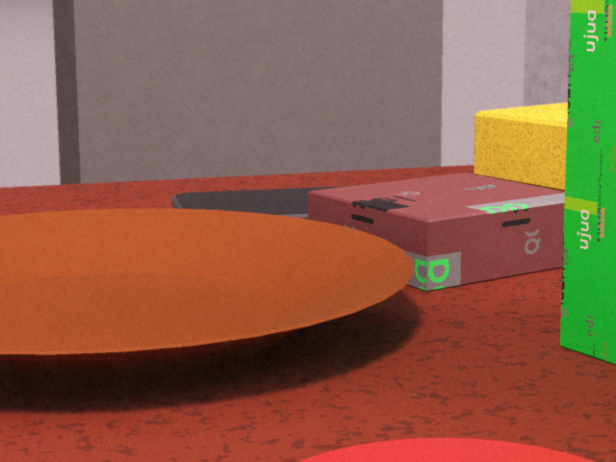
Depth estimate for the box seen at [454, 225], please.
49.8 cm

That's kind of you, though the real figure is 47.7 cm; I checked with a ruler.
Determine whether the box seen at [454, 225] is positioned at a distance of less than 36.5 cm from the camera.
No

